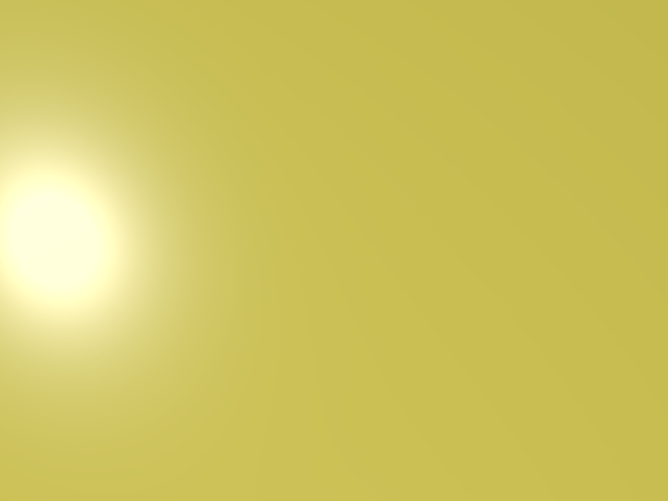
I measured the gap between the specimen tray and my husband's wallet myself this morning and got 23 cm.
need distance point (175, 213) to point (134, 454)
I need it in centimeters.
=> I get 6.9 cm.
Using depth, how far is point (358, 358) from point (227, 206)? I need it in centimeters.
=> approx 5.7 cm
